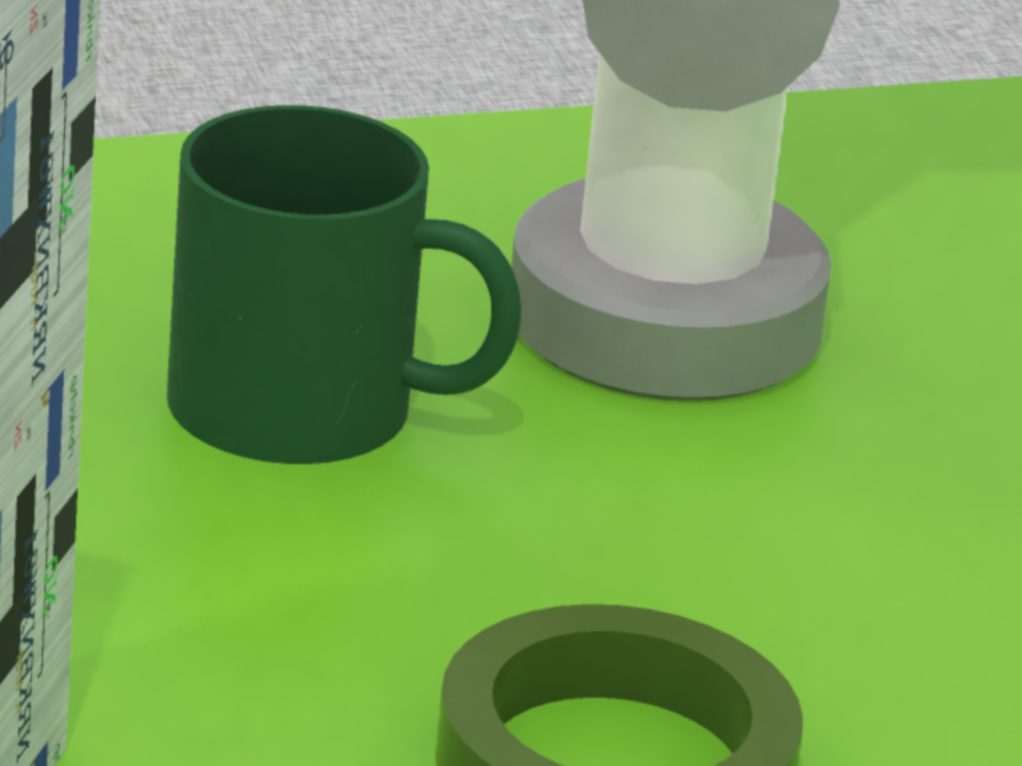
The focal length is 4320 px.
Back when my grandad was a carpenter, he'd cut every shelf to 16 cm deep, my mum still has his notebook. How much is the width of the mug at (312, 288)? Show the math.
Distance: about 140.1 cm
Opposite edges: (173, 277), (518, 297)
Size in pixels = sqrt((518 - 173)^2 + (297 - 277)^2) = 346 px
Physical size = distance * size in pixels / focal length = 140.1 * 346 / 4320 = 11.2 cm
